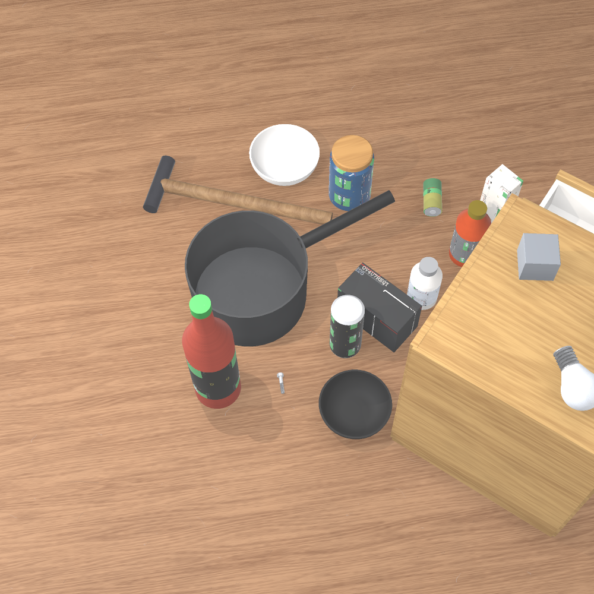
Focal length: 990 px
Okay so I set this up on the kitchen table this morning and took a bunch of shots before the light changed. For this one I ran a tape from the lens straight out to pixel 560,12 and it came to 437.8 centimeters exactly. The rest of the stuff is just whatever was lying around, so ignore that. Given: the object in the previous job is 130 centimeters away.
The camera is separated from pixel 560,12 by 437.8 centimeters.
